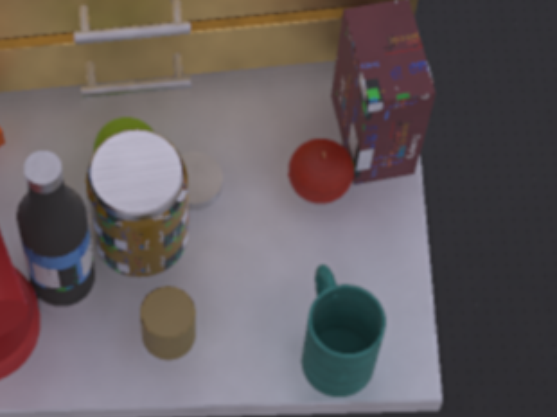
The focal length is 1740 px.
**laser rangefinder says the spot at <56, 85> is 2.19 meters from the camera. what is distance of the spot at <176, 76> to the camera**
Around 2.14 meters

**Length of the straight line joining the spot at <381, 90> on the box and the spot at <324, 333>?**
Around 0.31 meters

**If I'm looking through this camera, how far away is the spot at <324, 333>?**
Around 2.09 meters

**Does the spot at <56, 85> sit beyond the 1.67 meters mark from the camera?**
Yes

